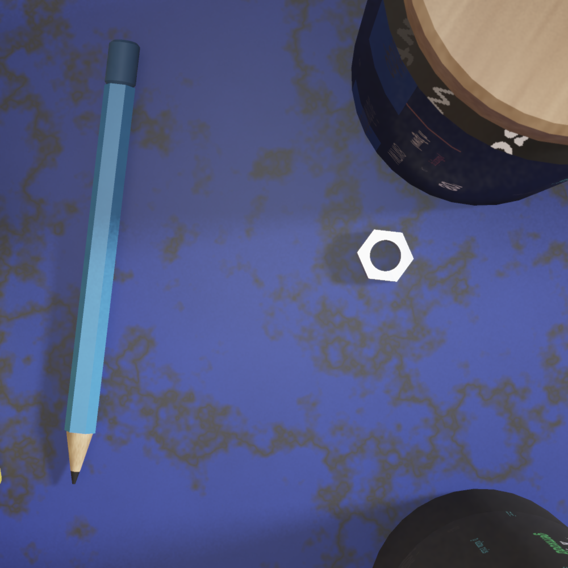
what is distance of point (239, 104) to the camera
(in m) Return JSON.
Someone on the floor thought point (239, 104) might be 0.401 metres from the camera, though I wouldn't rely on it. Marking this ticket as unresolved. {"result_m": 0.383}
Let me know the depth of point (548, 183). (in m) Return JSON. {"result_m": 0.305}
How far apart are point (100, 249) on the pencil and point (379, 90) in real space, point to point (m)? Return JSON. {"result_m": 0.115}
